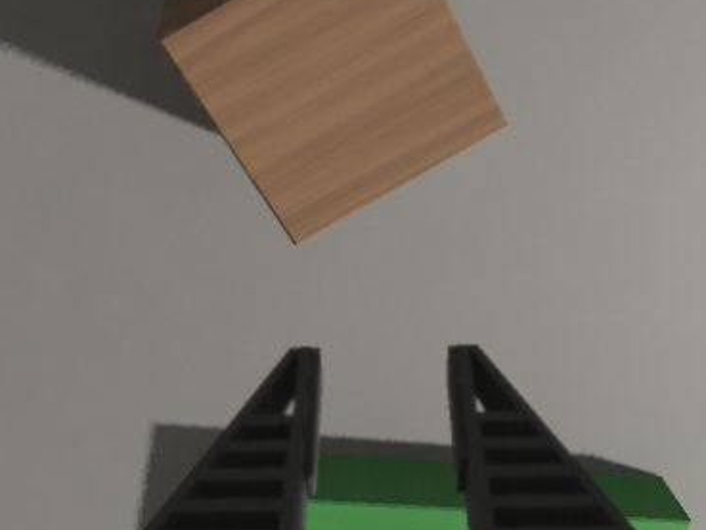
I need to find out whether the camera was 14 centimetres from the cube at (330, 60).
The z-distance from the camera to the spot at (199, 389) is 29 centimetres.
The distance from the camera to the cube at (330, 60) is 19 centimetres.
